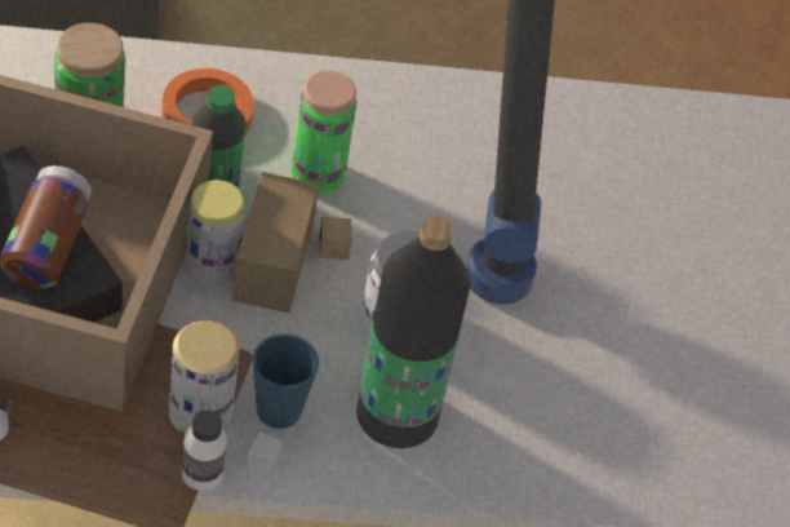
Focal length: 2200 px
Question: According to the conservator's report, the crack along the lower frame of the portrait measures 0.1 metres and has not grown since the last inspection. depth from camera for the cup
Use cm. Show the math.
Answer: Physical span ≈ 10.0 cm
Edges: (285, 333), (285, 428)
Span in pixels = 428 - 333 = 95 px
Distance from the camera = focal length · physical span / span in pixels = 2200 · 10.0 / 95 = 231.6 cm
